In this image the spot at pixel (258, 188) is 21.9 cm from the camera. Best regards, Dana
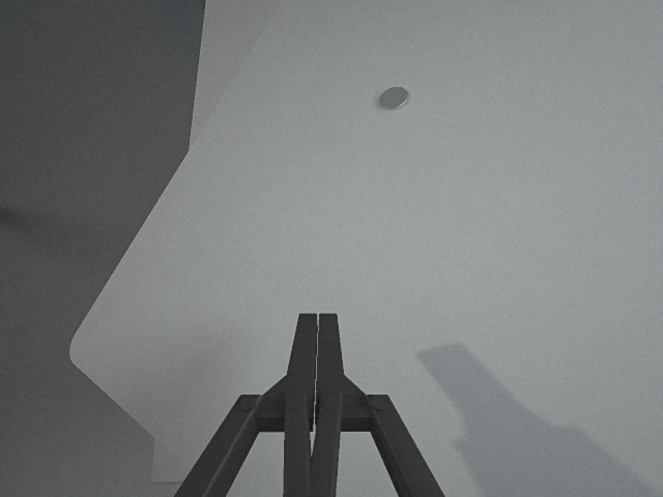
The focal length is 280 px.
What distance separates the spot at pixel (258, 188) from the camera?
21.9 cm
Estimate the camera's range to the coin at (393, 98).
approximately 20.7 cm
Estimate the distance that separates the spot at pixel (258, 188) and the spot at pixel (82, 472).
approximately 138.8 cm
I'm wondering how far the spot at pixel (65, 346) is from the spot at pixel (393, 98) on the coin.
approximately 167 cm
